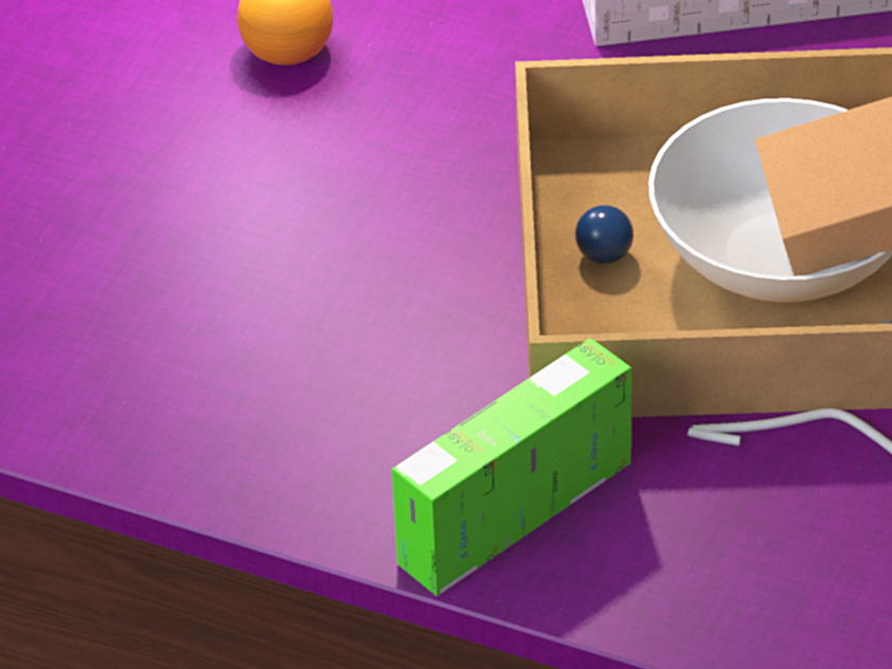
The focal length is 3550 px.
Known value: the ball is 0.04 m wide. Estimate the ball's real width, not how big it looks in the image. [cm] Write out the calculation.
Real span ≈ 4.0 cm (given)
There's nothing to calculate: the width is 4.0 cm.
